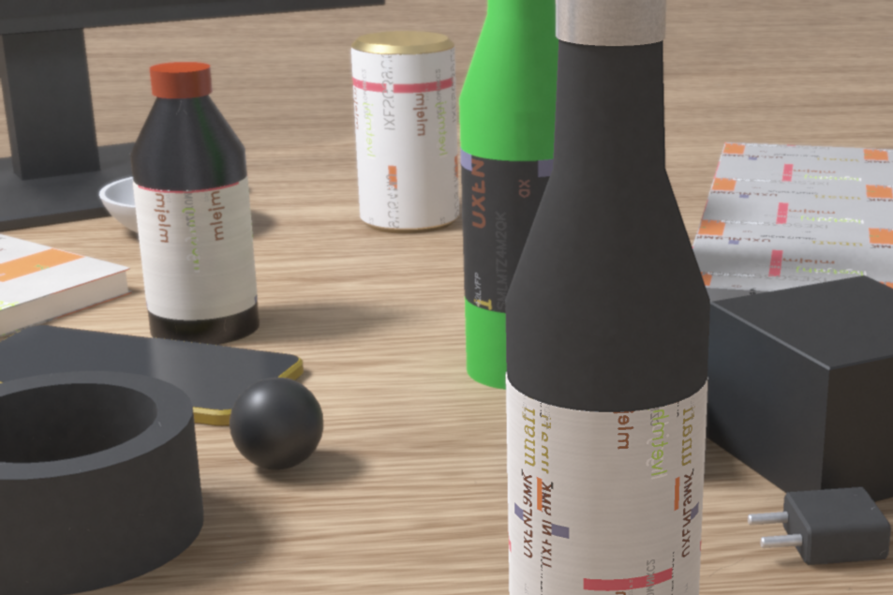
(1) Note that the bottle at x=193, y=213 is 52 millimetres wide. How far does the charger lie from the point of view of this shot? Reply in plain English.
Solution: The camera is 517 millimetres from the charger.
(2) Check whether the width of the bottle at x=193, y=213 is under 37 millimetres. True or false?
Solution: False
